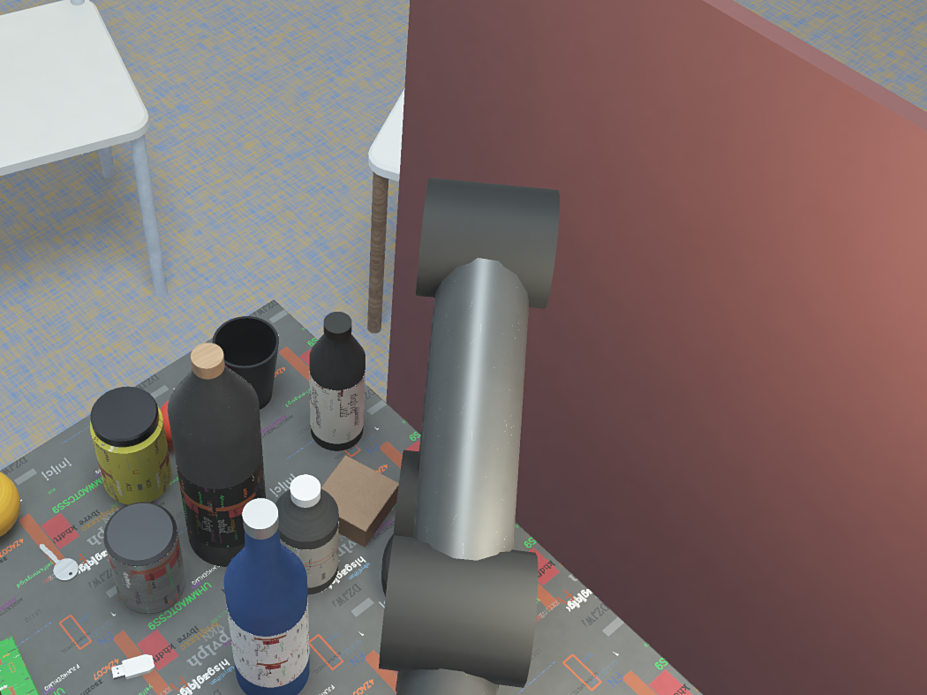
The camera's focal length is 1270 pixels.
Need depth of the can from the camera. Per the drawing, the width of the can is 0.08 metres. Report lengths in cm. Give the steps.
True size = 8.0 cm (from the question)
Edge pixels: (111, 566), (180, 549)
Size in pixels = sqrt((180 - 111)^2 + (566 - 549)^2) = 71 px
Depth = focal length * true size / size in pixels = 1270 * 8.0 / 71 = 143.1 cm
